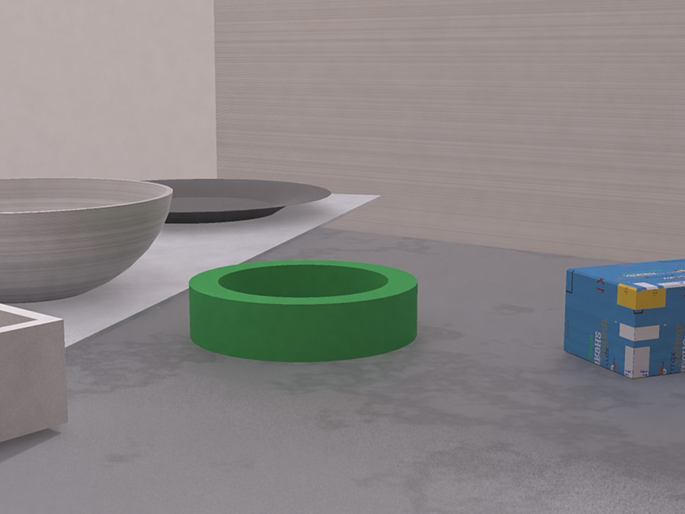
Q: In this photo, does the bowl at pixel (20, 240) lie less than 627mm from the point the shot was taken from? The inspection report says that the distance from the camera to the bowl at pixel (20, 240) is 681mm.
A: No.
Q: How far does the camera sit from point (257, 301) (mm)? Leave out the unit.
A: 612
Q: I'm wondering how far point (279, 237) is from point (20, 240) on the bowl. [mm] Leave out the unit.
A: 358
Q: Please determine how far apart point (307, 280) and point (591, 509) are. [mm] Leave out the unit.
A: 339
